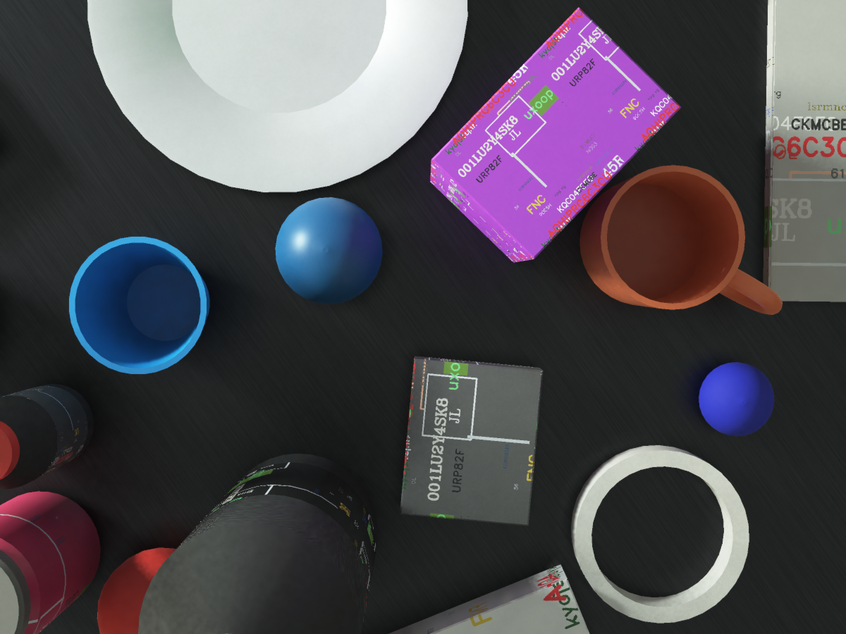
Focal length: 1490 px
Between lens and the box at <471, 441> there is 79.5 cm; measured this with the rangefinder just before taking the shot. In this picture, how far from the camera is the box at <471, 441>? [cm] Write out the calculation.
Distance from the camera = 79.5 cm (as stated)
So the depth is 79.5 cm.
